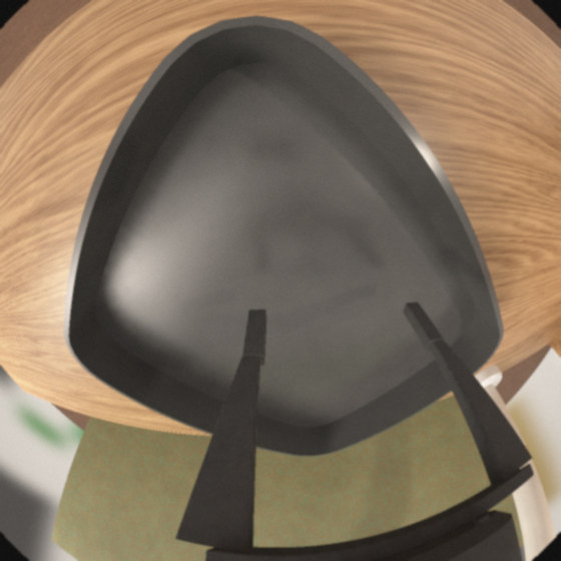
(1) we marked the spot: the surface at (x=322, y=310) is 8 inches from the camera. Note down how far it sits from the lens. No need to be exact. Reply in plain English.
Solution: You said it's 8 inches.
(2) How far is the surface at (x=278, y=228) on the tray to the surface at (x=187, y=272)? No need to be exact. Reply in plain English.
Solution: It comes to 3 inches.
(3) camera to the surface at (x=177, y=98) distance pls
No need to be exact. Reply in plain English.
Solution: 4 inches.
